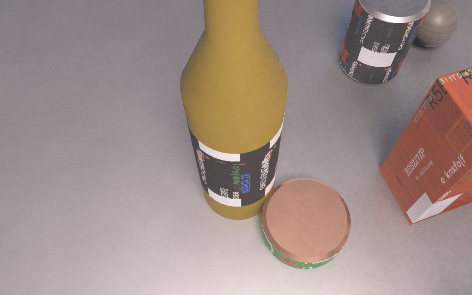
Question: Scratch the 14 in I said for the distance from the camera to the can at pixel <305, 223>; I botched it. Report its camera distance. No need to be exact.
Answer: 16 in

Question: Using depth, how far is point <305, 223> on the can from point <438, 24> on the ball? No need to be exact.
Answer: 11 in

